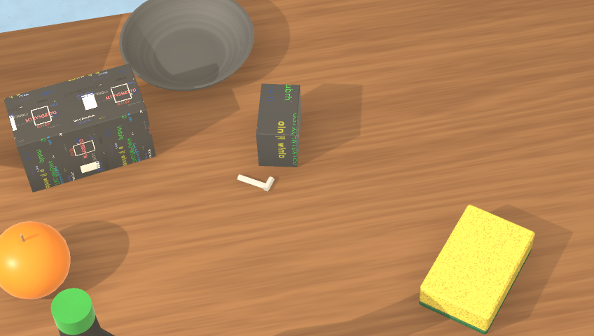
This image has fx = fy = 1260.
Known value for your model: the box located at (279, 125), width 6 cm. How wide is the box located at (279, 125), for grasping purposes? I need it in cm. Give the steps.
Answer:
Actual span ≈ 6.0 cm (given)
Answer: 6.0 cm
